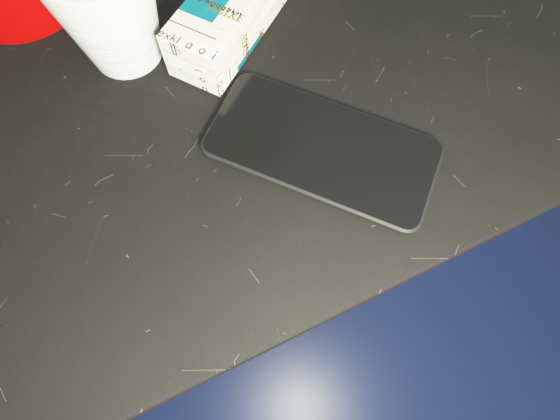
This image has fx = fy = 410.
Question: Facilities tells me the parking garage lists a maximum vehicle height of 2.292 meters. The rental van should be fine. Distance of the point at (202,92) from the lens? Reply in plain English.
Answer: Measured from the camera, the point at (202,92) is 0.31 meters away.

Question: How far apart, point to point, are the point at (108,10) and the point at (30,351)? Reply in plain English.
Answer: The segment joining the point at (108,10) and the point at (30,351) has a length of 0.208 meters.

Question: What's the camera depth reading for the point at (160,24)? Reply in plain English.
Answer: The camera sees the point at (160,24) at a depth of 0.334 meters.

